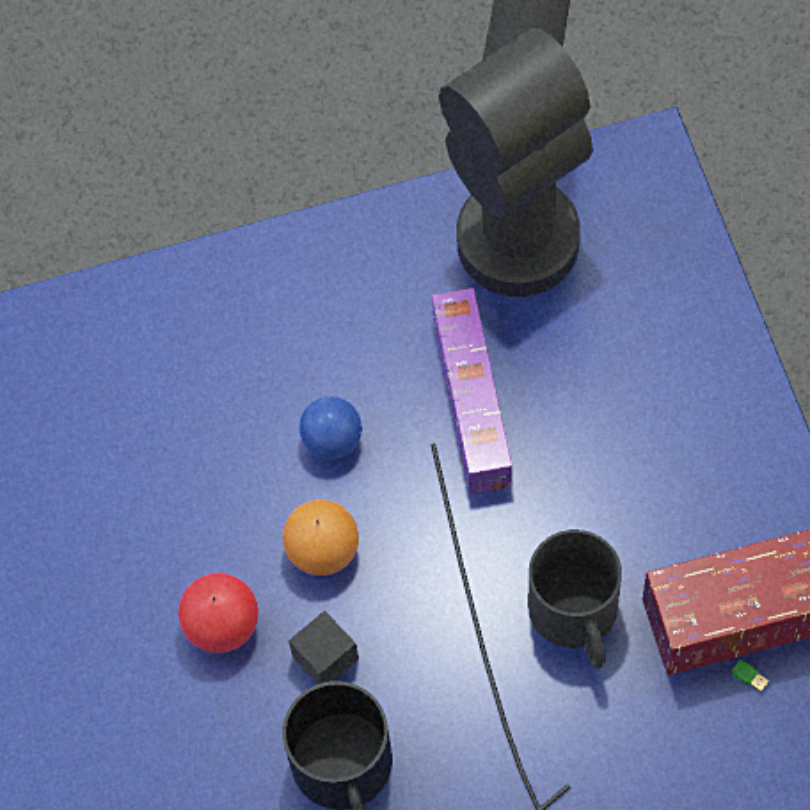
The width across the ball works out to 6 cm.
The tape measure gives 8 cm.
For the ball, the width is 8 cm.
